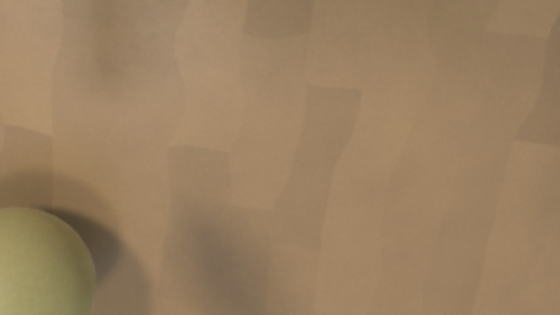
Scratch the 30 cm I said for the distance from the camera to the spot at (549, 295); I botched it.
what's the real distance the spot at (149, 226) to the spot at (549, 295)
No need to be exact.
around 12 cm
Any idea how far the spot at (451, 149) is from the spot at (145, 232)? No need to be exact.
around 9 cm
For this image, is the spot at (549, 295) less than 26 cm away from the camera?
yes
